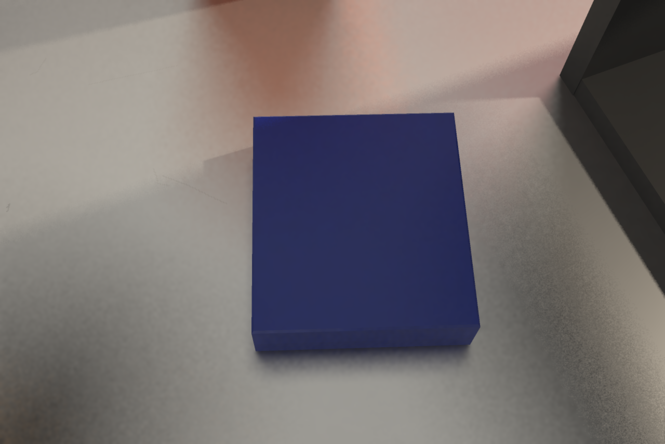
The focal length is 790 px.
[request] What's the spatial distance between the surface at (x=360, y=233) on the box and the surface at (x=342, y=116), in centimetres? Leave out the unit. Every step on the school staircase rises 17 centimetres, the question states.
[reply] 5.1
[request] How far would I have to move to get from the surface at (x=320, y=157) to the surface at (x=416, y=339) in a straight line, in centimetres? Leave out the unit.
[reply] 7.7
